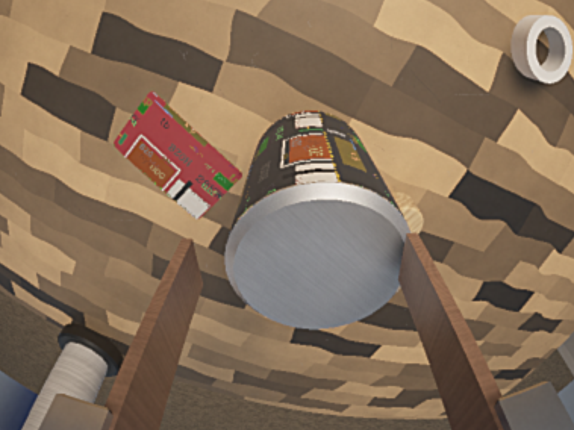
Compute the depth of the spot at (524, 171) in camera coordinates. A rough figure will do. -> approximately 0.22 m
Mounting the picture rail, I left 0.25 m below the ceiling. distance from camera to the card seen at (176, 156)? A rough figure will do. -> approximately 0.21 m
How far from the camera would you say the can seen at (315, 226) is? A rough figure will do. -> approximately 0.11 m
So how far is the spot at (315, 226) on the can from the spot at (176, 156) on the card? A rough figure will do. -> approximately 0.14 m
